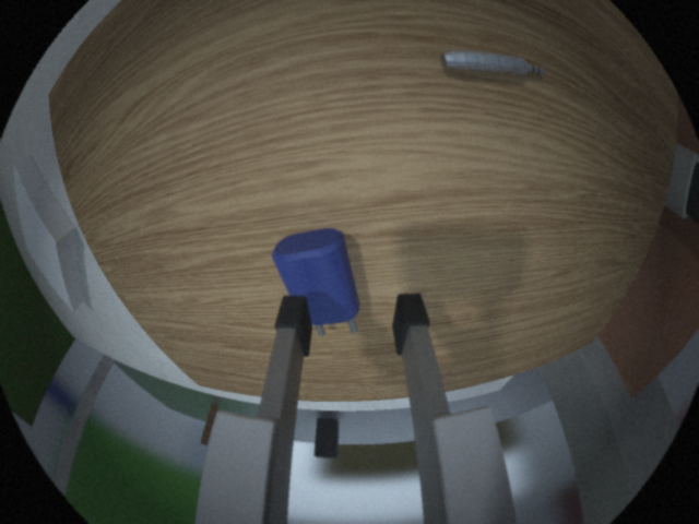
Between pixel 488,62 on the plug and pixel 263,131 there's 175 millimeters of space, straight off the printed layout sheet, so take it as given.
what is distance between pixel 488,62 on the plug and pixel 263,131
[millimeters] 175 millimeters
